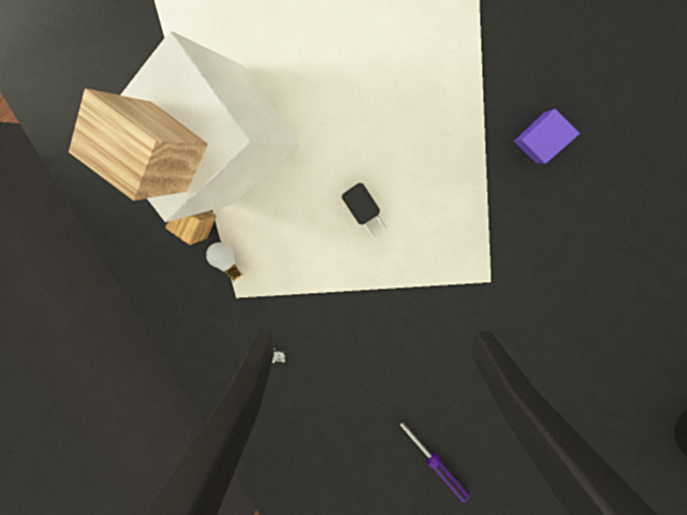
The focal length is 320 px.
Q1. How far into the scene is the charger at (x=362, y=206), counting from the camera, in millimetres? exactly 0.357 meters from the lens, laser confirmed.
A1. Measured from the camera, the charger at (x=362, y=206) is 357 mm away.

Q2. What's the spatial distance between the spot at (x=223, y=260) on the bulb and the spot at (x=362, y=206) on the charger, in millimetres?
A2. The distance from the spot at (x=223, y=260) on the bulb to the spot at (x=362, y=206) on the charger is 196 mm.

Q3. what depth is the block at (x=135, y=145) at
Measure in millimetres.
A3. Measured from the camera, the block at (x=135, y=145) is 227 mm away.

